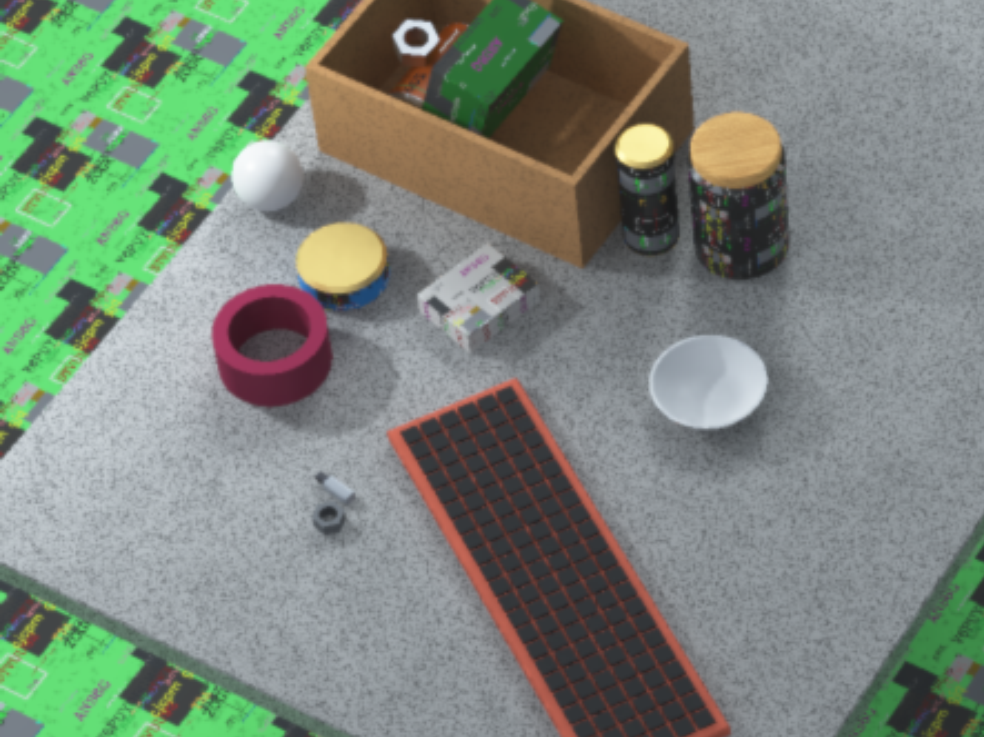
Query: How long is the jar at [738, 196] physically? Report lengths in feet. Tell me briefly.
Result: Around 0.5 feet long.
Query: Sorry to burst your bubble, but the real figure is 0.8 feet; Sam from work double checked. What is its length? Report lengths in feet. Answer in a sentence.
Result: It's 0.8 feet.
